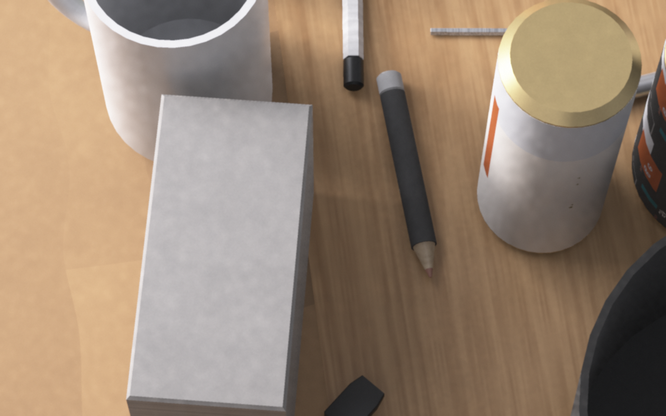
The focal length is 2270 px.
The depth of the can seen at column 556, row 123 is 82.6cm.
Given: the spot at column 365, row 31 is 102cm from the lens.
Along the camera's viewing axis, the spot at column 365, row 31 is 102cm out.
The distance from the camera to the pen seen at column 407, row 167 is 98.2cm.
